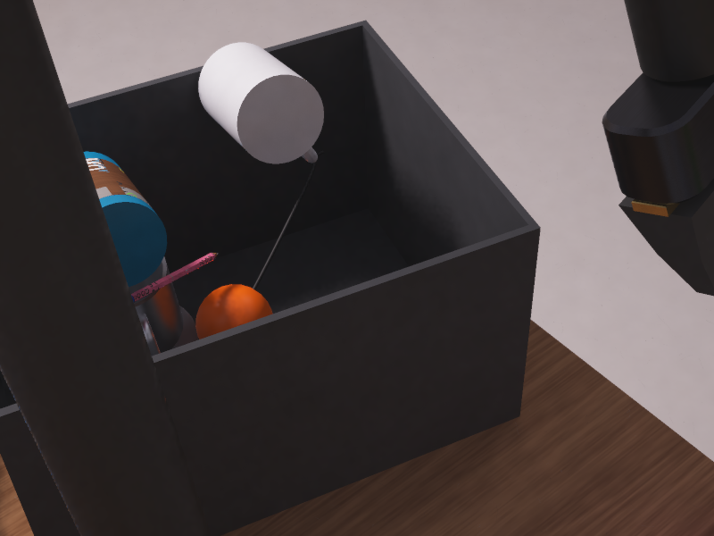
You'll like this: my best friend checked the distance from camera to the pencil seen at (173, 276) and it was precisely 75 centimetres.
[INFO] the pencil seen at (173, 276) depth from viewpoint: 75 centimetres
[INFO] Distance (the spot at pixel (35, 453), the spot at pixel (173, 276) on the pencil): 16 centimetres
